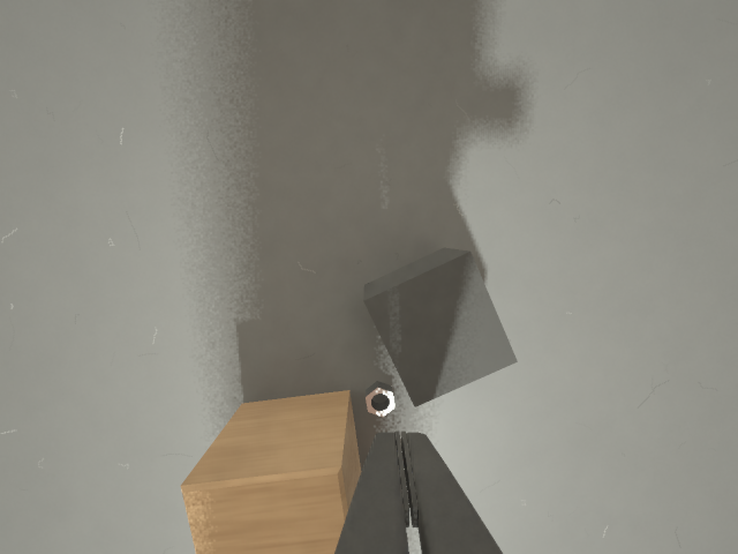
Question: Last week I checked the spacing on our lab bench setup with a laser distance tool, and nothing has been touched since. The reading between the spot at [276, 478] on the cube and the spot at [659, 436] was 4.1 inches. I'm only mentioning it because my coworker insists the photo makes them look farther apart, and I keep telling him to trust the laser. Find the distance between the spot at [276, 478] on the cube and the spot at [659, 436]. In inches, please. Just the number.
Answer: 4.1

